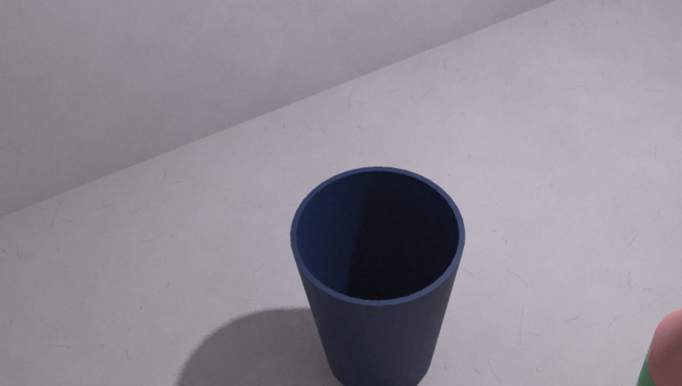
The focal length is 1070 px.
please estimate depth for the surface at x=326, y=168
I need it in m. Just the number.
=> 0.719
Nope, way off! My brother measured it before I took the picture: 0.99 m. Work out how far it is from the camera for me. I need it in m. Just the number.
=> 0.99
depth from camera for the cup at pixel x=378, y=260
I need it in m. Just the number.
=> 0.844
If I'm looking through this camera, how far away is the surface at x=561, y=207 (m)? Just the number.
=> 0.95
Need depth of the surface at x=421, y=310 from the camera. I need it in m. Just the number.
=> 0.725
